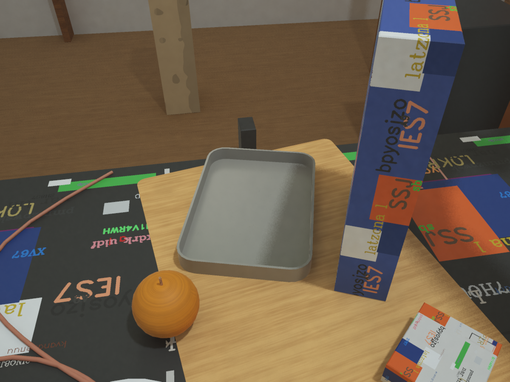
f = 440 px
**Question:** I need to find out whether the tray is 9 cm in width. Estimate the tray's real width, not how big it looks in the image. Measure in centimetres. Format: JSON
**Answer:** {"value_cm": 15.5}

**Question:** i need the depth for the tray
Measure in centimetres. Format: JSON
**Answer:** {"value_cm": 55.5}

